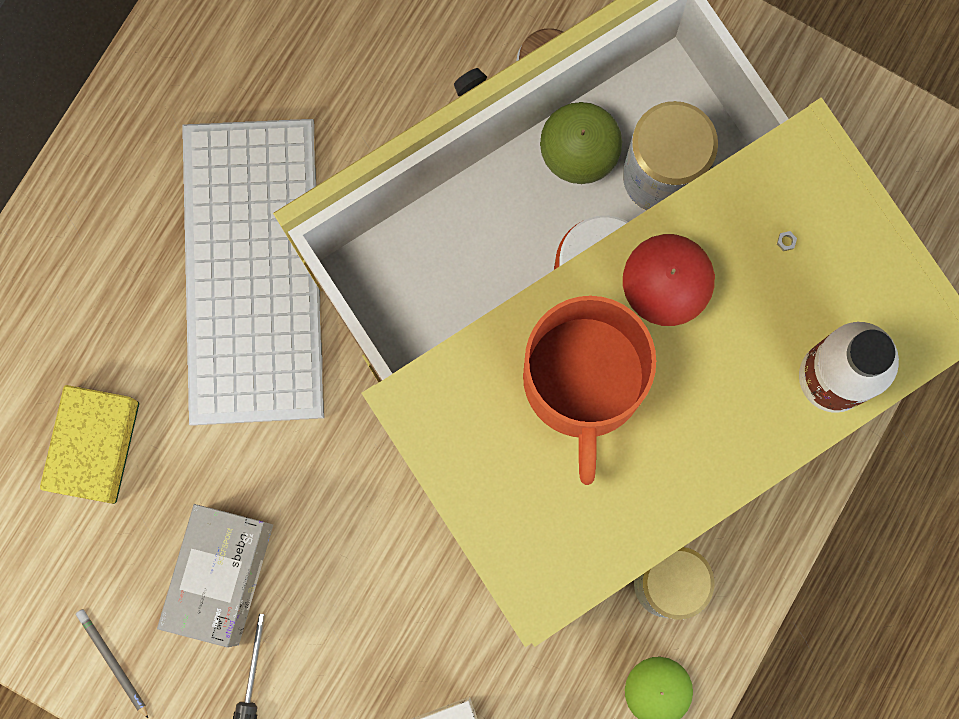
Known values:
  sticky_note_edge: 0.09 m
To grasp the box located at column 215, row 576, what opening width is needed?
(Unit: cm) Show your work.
Depth ≈ 172.7 cm
Endpoints: (175, 565), (254, 588)
Size in pixels = √((254 − 175)² + (588 − 565)²) = 82 px
Focal length ≈ 1850 px
Actual size = depth × size in pixels / focal length = 172.7 × 82 / 1850 = 7.7 cm
